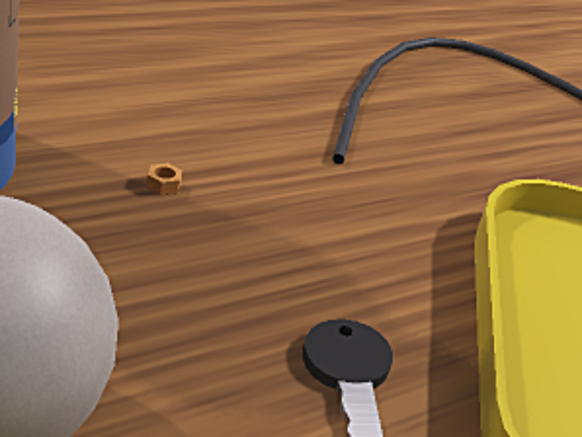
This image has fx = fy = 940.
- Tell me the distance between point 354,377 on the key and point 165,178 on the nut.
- about 93 millimetres
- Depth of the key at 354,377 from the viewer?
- about 237 millimetres
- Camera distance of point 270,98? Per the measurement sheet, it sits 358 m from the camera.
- That 358 m doesn't fit this picture. I'd estimate 358 millimetres.
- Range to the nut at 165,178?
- about 293 millimetres
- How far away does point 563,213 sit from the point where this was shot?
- about 322 millimetres
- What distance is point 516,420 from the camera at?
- about 235 millimetres
